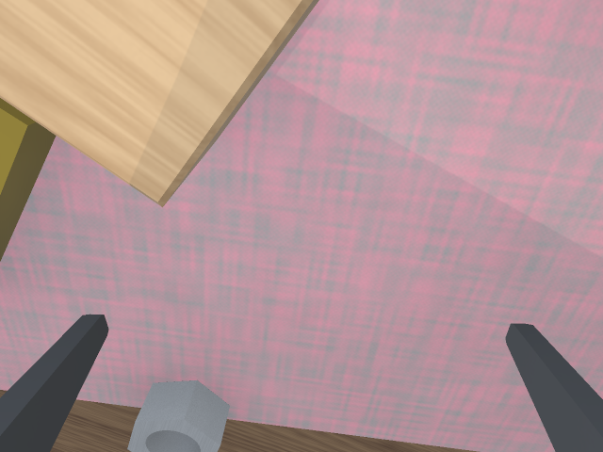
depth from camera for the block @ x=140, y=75 5.9 centimeters
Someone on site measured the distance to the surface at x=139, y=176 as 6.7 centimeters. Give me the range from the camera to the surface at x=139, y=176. 6.7 centimeters
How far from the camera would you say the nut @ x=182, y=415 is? 14.2 centimeters
